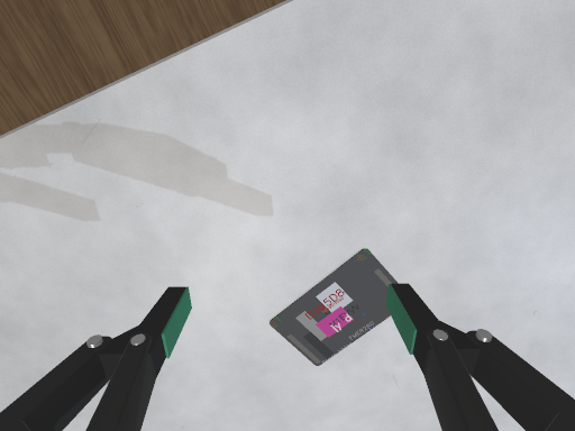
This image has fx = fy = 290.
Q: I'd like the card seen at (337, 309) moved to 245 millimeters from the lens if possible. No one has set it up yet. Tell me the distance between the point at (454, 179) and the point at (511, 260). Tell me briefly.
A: I get 73 millimeters.
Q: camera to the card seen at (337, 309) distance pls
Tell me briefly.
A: The card seen at (337, 309) sits about 199 millimeters away.
